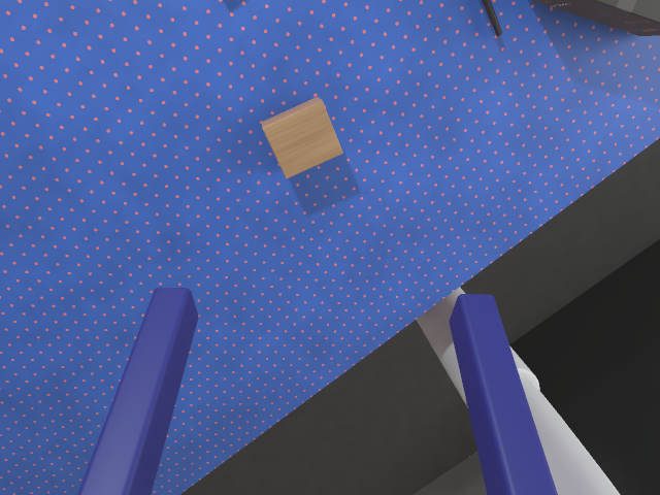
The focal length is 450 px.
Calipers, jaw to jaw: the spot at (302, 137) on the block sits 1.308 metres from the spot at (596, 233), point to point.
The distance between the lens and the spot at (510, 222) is 0.405 metres.
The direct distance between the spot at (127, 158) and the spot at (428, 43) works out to 0.24 metres.
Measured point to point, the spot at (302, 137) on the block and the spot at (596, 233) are 1.308 metres apart.
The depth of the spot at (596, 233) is 1.341 metres.
